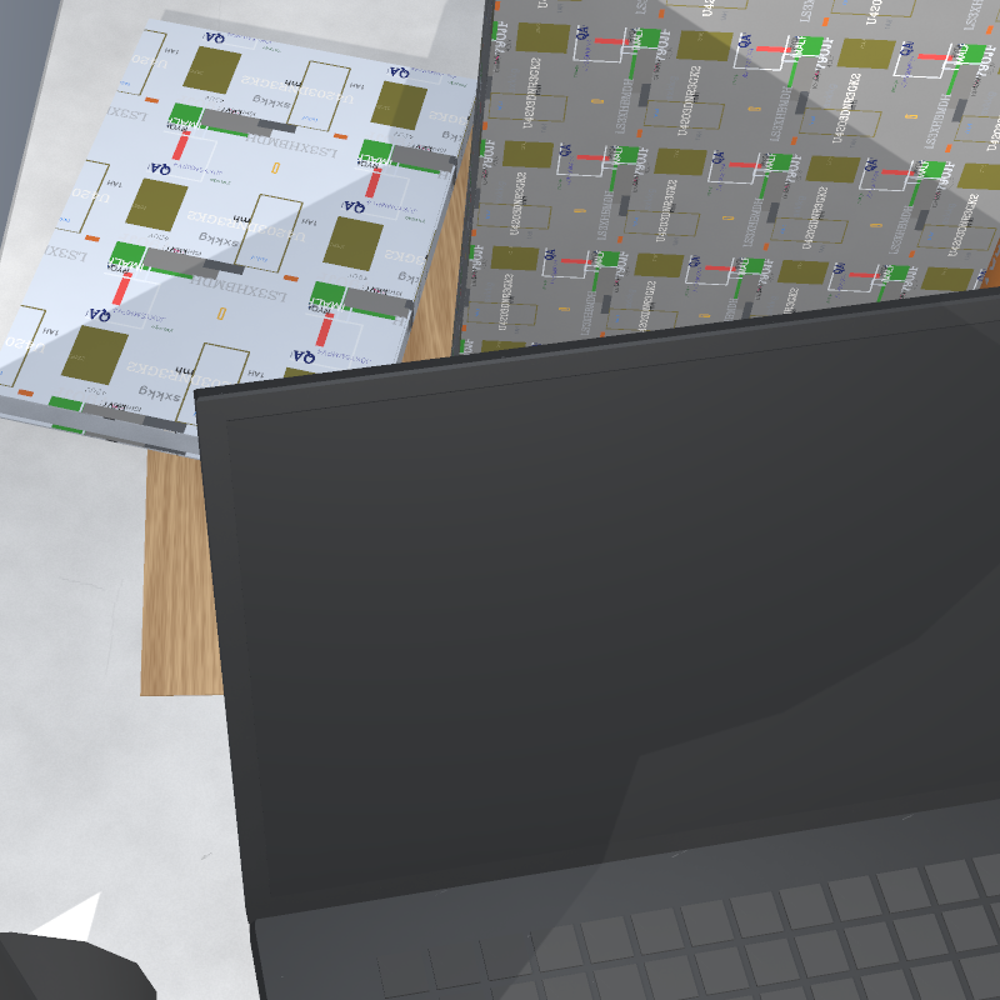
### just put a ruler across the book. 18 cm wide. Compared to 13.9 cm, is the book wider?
Yes.

